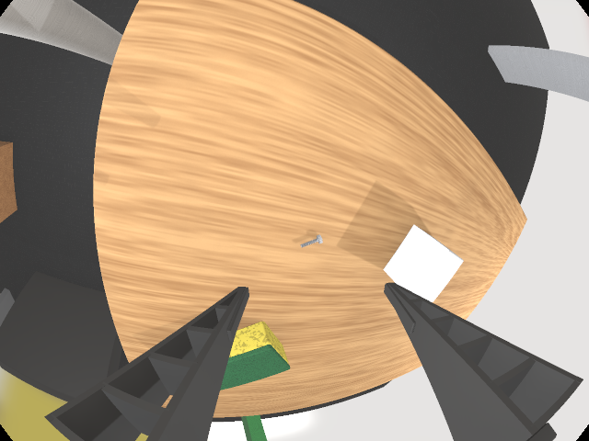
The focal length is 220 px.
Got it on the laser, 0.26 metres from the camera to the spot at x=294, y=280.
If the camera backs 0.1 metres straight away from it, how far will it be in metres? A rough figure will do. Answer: 0.36 metres
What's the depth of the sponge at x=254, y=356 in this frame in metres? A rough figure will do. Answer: Roughly 0.24 metres
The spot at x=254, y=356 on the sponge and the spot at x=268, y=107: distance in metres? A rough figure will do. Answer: Roughly 0.27 metres
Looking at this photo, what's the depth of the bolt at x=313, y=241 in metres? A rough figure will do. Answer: Roughly 0.23 metres
